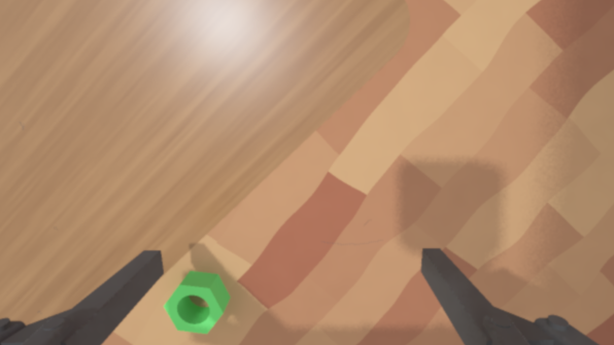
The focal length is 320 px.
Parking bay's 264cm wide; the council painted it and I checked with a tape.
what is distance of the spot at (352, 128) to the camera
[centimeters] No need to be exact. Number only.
15
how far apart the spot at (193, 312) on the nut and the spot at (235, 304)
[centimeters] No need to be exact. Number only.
2
